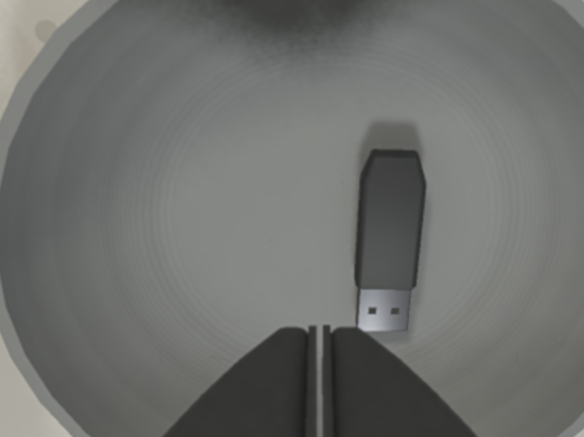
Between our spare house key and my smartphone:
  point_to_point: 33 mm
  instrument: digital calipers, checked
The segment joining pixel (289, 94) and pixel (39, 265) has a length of 61 mm.
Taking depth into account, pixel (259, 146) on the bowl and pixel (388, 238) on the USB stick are 34 mm apart.
